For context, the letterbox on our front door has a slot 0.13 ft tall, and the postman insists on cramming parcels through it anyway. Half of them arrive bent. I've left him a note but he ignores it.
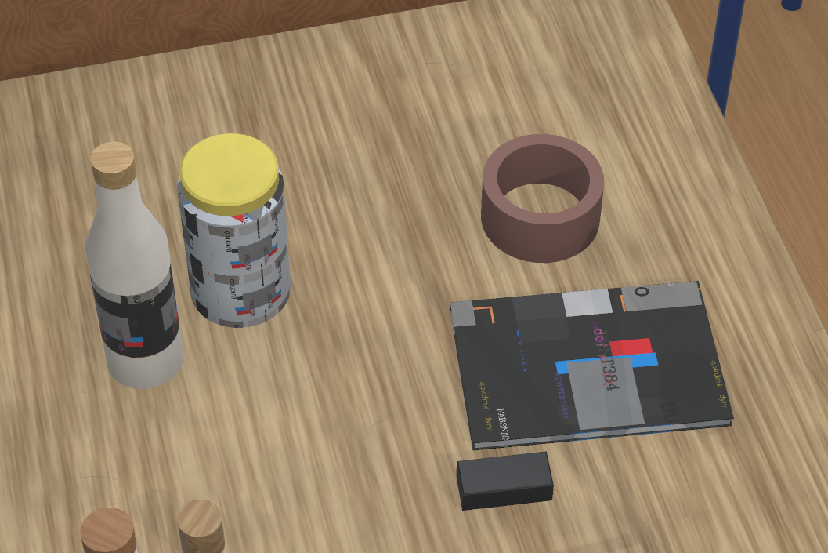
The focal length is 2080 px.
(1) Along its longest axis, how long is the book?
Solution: ~0.7 ft
